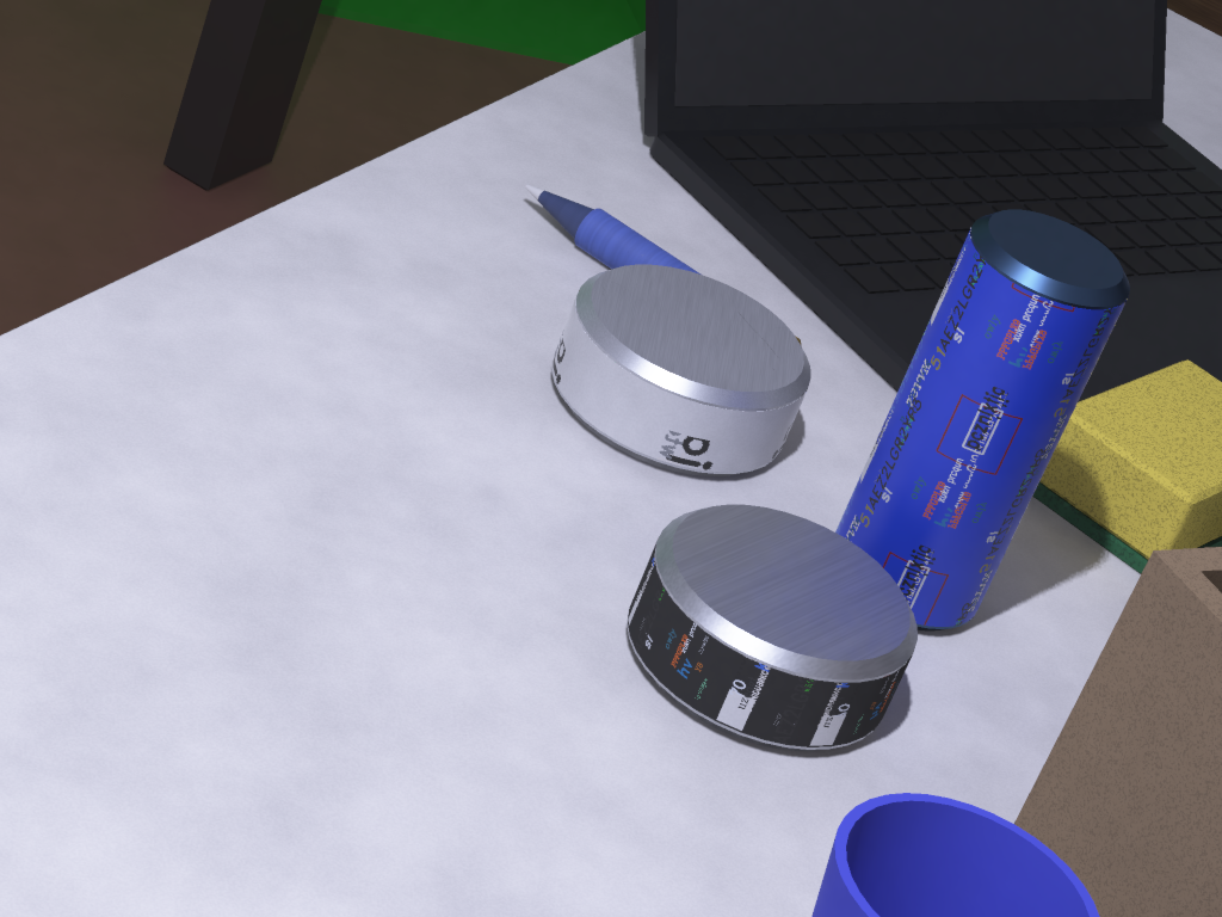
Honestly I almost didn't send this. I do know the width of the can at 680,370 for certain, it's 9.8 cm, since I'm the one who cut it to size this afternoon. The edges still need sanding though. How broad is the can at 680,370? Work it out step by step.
Physical span = 9.8 cm (given)
Answer: 9.8 cm
